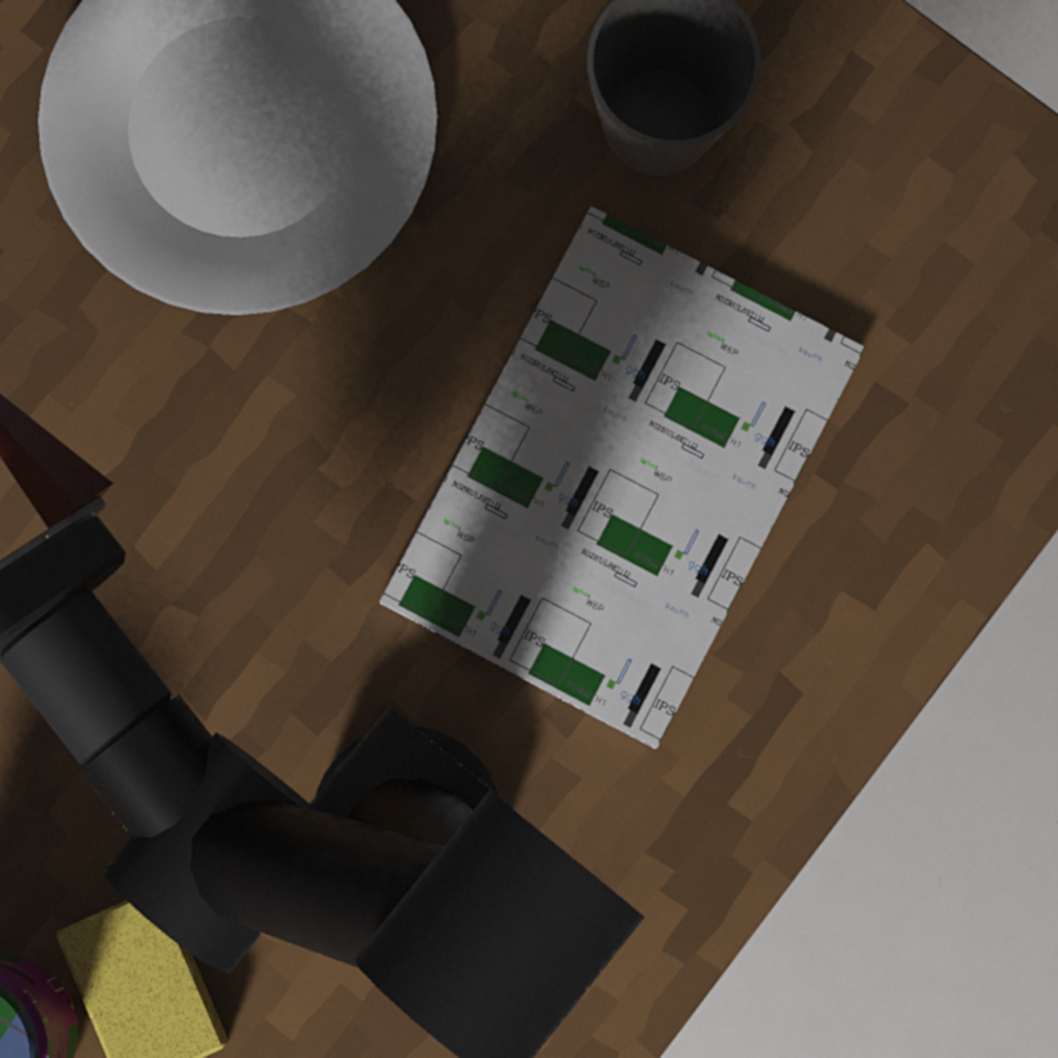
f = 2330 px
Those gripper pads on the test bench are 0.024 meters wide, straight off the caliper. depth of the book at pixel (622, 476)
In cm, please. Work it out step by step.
Physical size ≈ 24.3 cm
Edges: (518, 675), (725, 276)
Size in pixels = √((725 − 518)² + (675 − 276)²) = 449 px
Depth = focal length × physical size ÷ size in pixels = 2330 × 24.3 ÷ 449 = 126.1 cm
